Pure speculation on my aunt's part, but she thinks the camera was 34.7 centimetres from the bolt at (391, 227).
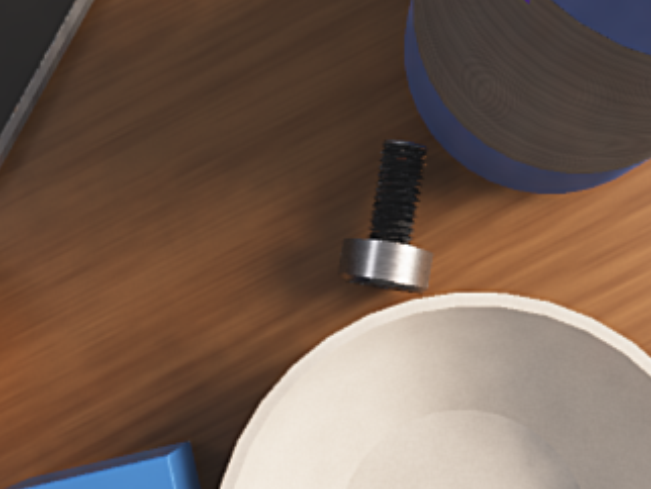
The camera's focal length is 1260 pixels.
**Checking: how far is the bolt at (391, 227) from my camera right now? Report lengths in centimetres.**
Its depth is about 31 centimetres.

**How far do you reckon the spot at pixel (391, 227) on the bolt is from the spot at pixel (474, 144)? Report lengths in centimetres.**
About 3 centimetres.

